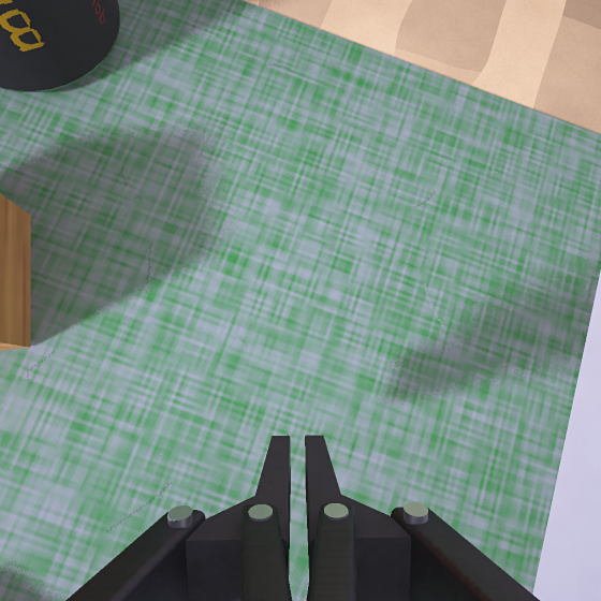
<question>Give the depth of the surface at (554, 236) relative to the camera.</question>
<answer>17.8 cm</answer>
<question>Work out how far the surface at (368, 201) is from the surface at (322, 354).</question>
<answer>6.4 cm</answer>
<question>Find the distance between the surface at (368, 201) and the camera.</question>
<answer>17.4 cm</answer>
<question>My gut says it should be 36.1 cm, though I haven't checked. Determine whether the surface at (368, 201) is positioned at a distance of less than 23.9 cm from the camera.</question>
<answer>Yep</answer>
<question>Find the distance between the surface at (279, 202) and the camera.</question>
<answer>17 cm</answer>
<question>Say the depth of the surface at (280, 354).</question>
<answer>15.9 cm</answer>
